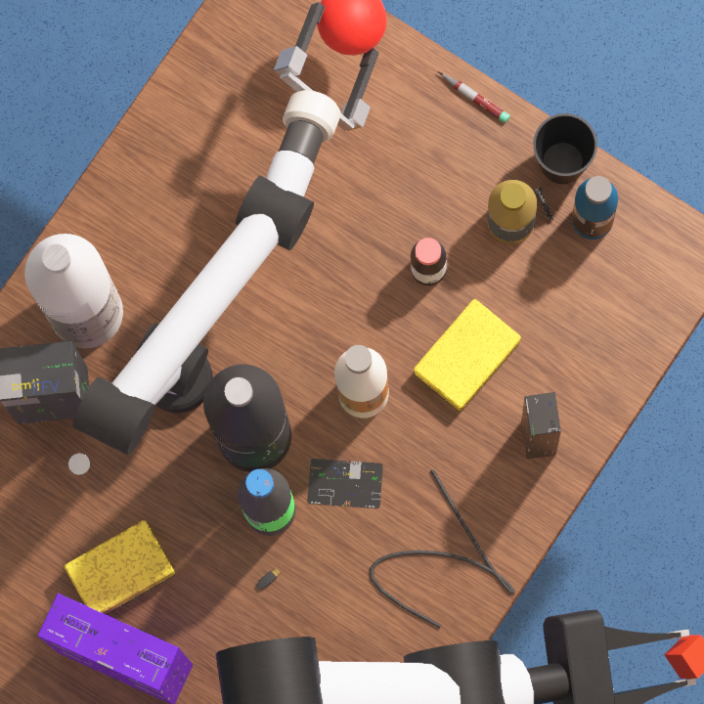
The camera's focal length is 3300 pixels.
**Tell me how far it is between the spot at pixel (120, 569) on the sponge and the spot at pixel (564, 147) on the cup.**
0.7 metres.

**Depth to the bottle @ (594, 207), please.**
3.8 metres.

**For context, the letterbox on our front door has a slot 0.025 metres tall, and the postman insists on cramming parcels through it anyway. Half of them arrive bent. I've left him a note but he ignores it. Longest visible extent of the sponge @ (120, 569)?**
0.1 metres.

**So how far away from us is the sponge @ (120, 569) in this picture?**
3.8 metres.

